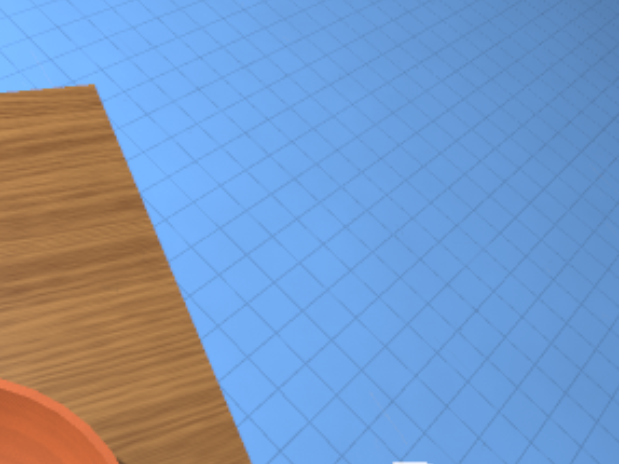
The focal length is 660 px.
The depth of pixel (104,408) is 22.8 centimeters.
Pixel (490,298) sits 32.6 centimeters from the camera.
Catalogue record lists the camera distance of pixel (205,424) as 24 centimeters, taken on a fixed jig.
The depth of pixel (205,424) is 24 centimeters.
